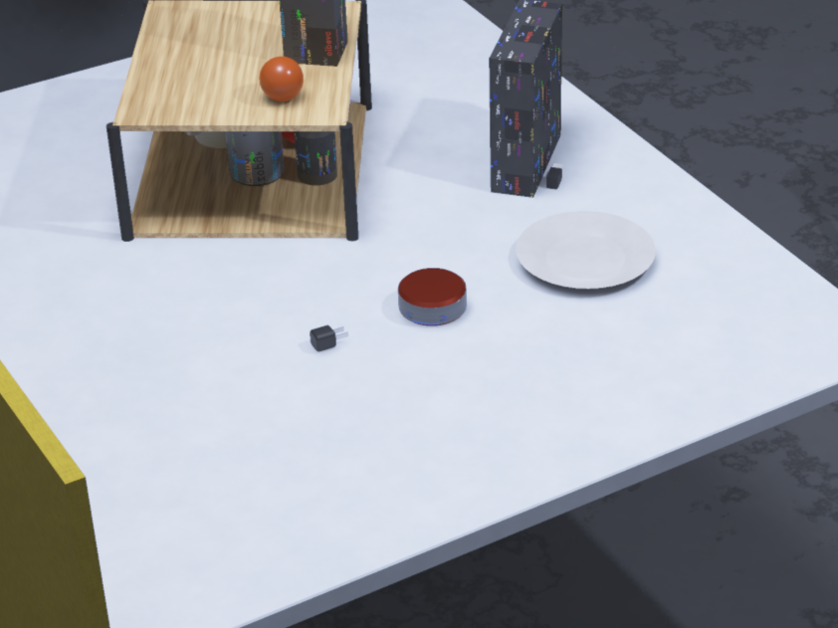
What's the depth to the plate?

Approx. 2.77 meters.

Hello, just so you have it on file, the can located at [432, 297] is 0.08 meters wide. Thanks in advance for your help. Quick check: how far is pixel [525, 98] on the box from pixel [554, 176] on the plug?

Approx. 0.14 meters.

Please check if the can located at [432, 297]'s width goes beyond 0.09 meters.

No.

